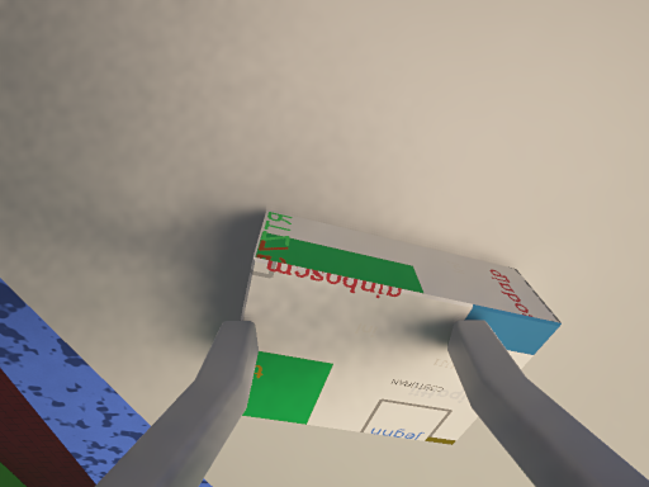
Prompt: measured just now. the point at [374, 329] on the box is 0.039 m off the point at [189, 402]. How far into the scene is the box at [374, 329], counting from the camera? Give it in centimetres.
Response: That's 7.4 cm.

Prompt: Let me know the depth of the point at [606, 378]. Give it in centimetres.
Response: The depth is 12 cm.

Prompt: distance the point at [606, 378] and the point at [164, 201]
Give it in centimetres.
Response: I get 15.6 cm.

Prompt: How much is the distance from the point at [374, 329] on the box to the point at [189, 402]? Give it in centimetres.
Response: It comes to 3.9 cm.

